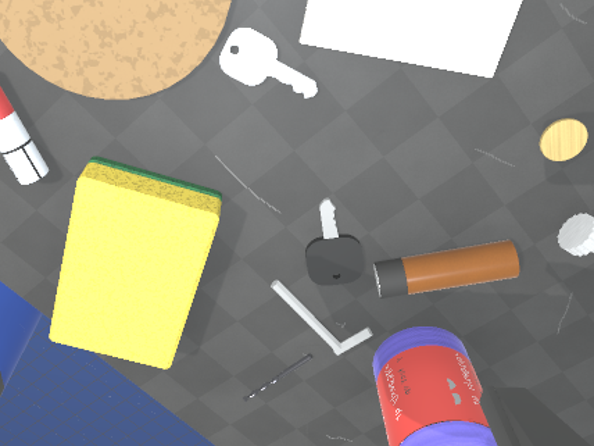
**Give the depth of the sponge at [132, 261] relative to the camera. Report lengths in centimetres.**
27

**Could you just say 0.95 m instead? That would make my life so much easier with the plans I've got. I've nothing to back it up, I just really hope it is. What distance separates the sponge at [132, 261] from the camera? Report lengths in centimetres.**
27

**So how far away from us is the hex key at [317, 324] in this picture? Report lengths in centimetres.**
32

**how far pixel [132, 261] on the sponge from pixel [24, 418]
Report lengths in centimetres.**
119.9

